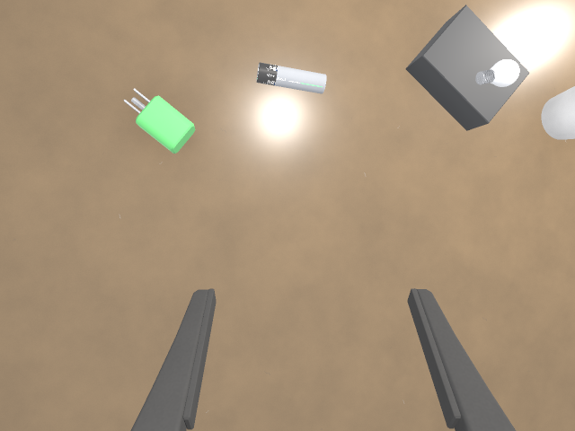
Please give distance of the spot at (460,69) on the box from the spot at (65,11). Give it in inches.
14
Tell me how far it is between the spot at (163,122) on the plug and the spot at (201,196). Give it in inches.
3
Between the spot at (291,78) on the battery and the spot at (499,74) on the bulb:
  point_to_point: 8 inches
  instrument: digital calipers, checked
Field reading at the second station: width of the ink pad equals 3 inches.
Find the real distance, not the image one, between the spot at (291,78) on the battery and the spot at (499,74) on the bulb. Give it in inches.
8
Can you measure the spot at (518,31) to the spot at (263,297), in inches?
17
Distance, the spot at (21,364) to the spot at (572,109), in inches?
24
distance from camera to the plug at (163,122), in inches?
14
